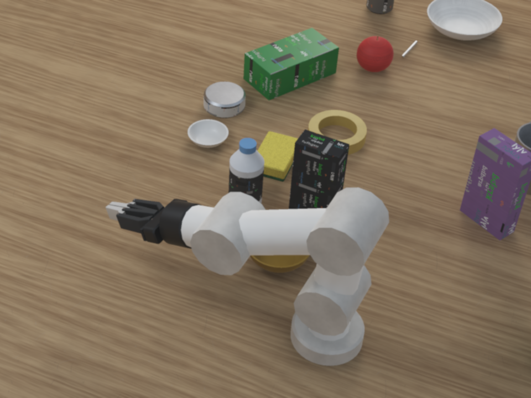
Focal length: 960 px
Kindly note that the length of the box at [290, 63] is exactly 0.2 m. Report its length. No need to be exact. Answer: 0.2 m.
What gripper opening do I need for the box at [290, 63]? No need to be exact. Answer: Roughly 0.1 m.
